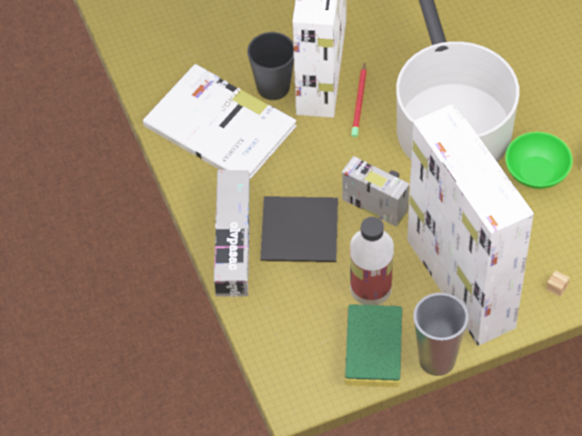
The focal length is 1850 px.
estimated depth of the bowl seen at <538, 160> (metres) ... 2.61
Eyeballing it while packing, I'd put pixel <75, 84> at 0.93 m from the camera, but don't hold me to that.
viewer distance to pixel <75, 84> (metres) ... 3.62
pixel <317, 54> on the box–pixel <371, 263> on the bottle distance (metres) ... 0.33
